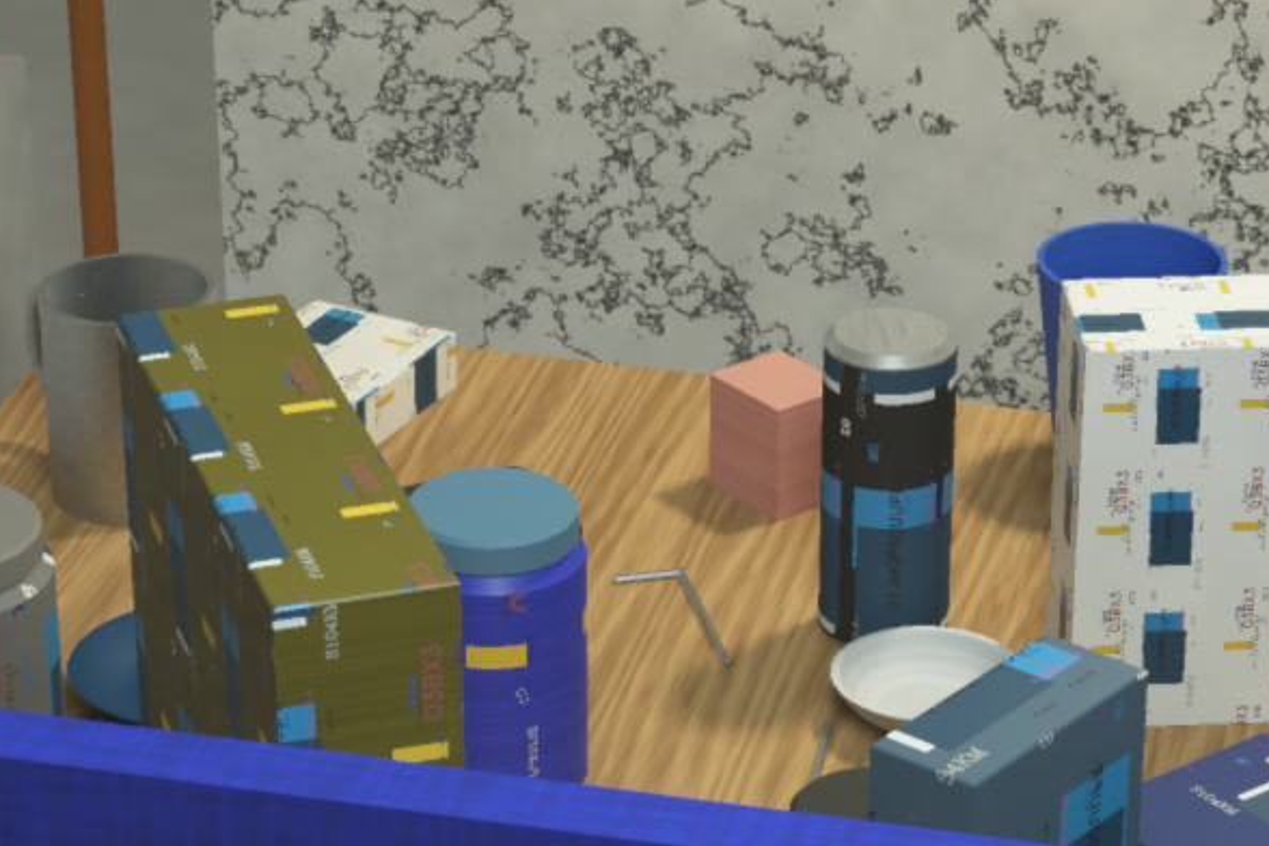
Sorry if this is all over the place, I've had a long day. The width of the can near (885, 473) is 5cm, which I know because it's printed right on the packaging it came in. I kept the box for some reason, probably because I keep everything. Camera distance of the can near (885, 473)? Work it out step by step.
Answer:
Actual size: about 5.0 cm (given)
Edges: (820, 476), (952, 479)
Size in pixels = sqrt((952 - 820)^2 + (479 - 476)^2) = 132 px
Focal length: about 4770 px
Depth = focal length * actual size / size in pixels = 4770 * 5.0 / 132 = 180.7 cm
